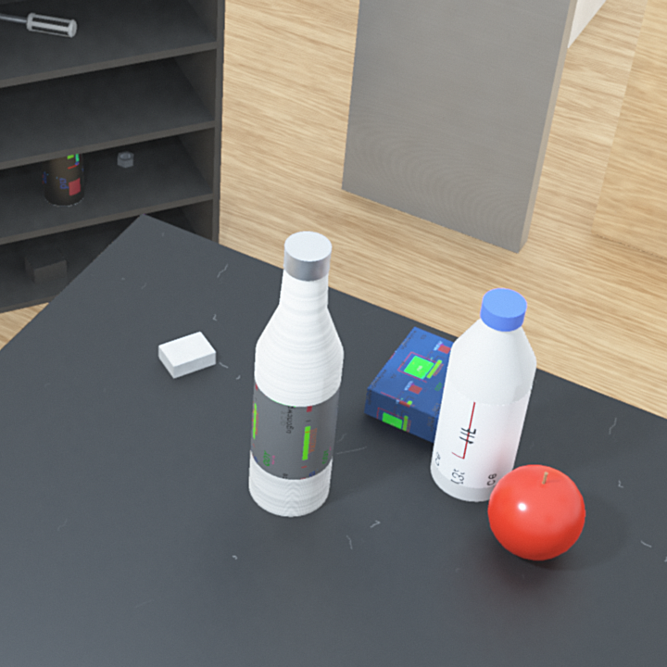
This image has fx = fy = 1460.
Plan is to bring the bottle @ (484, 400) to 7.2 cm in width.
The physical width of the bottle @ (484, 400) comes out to 5.9 cm.
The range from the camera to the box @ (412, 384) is 114.1 cm.
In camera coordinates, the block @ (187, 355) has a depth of 117.7 cm.
